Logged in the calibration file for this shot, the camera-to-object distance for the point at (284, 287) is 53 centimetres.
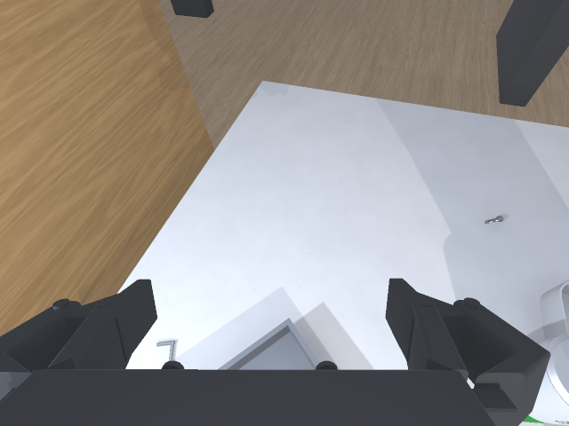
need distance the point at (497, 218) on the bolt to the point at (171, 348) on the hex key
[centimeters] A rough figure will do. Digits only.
65
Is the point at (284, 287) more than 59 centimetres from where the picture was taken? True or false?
False.
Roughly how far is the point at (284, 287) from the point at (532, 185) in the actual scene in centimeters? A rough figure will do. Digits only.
57
